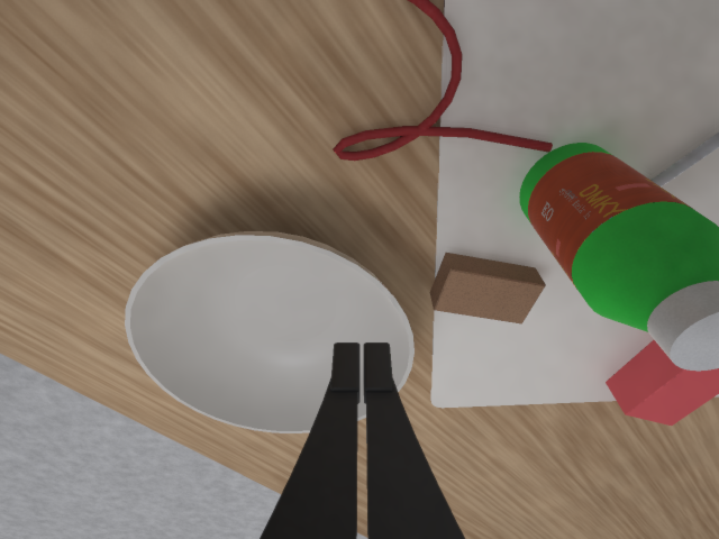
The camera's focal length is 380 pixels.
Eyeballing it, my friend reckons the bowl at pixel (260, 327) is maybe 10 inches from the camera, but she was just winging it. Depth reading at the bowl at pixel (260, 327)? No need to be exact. approximately 11 inches
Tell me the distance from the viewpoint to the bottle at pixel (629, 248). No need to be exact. approximately 6 inches
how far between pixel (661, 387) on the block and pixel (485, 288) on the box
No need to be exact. approximately 6 inches
